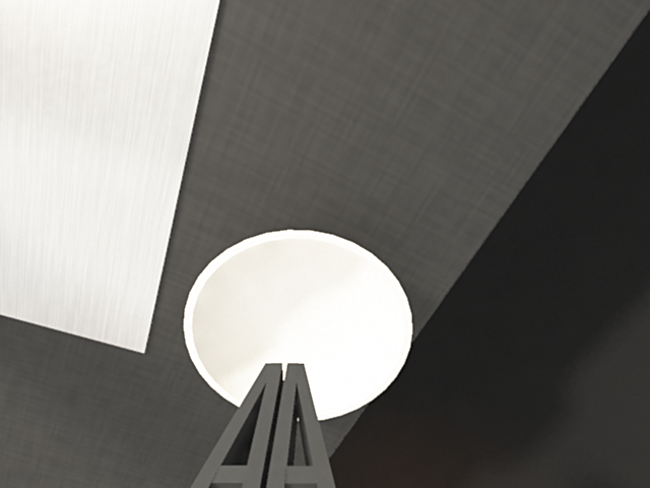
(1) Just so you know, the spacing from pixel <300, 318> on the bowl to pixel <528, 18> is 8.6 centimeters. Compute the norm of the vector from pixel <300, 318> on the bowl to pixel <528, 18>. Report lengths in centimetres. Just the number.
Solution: 8.6
